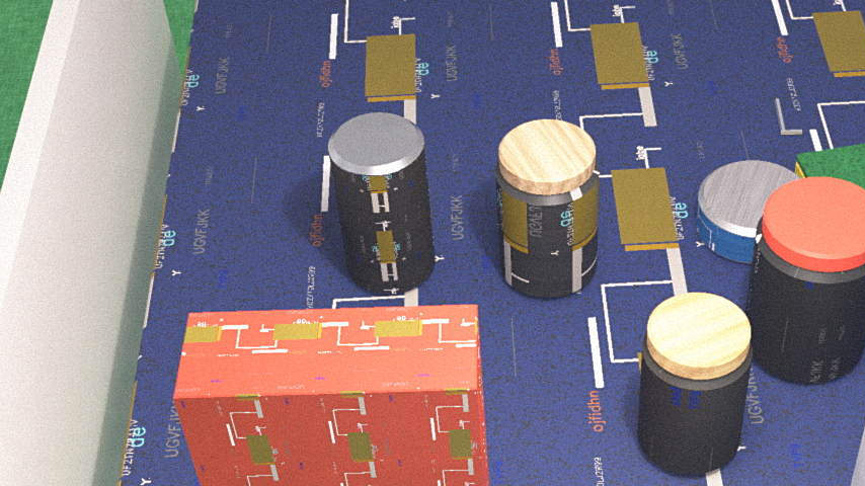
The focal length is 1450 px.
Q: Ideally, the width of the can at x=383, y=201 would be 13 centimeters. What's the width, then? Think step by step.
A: Depth ≈ 101.1 cm
Endpoints: (337, 208), (428, 198)
Apparent size = √((428 − 337)² + (208 − 198)²) = 92 px
Physical size = depth × apparent size ÷ focal length = 101.1 × 92 ÷ 1450 = 6.4 cm
